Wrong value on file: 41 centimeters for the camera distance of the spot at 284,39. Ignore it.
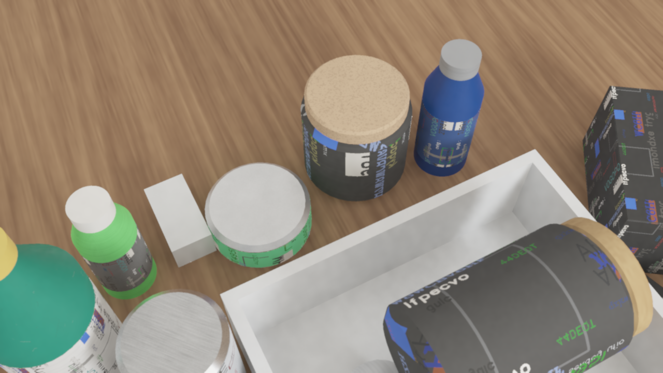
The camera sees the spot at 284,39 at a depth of 69 centimeters.
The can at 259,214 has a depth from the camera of 53 centimeters.
